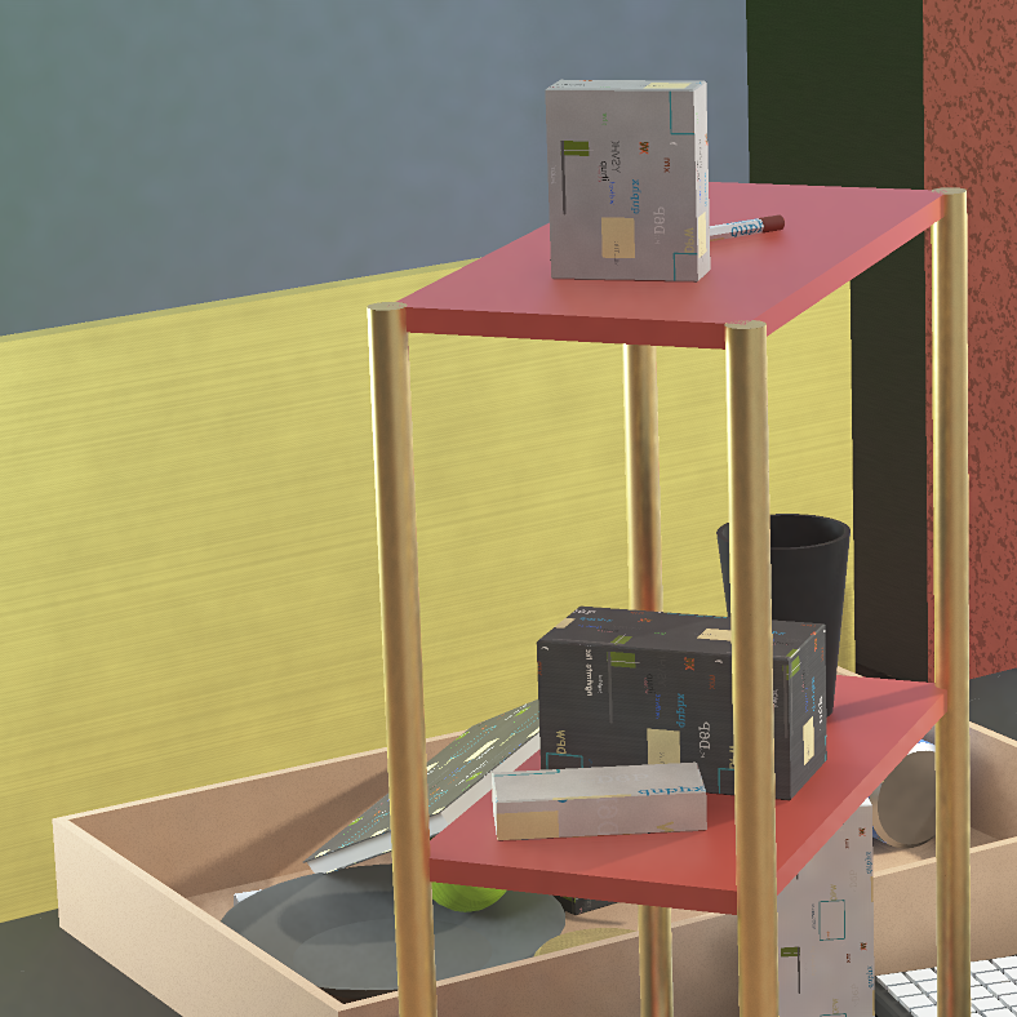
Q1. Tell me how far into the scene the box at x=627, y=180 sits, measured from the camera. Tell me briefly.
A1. The depth is 182 centimetres.

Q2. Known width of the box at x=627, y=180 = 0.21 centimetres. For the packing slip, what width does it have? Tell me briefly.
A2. That 0.21 centimetres doesn't fit this picture. I'd estimate 8 centimetres.

